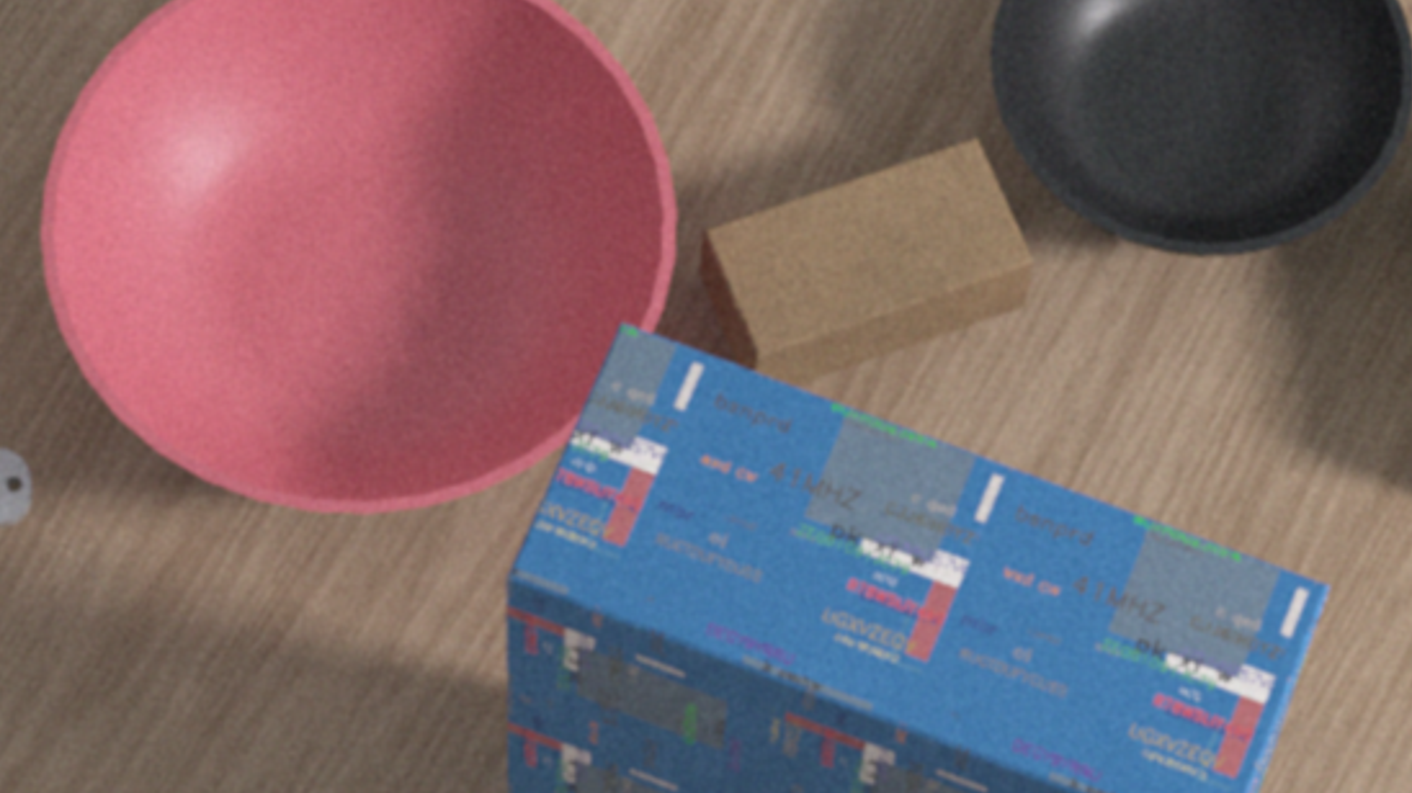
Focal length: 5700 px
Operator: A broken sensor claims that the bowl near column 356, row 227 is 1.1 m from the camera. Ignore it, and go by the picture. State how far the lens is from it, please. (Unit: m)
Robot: 1.4 m
